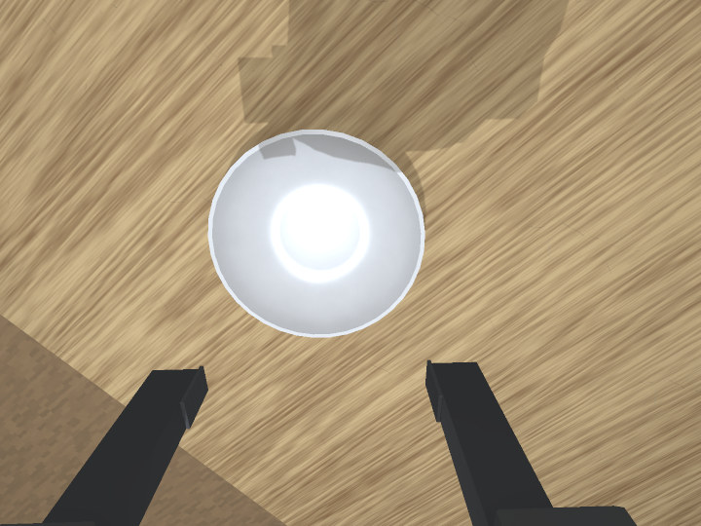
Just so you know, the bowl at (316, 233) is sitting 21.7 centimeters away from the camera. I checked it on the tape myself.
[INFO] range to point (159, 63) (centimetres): 18.8
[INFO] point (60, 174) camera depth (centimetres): 20.6
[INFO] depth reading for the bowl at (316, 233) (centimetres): 21.7
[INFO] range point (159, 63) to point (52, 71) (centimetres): 5.5
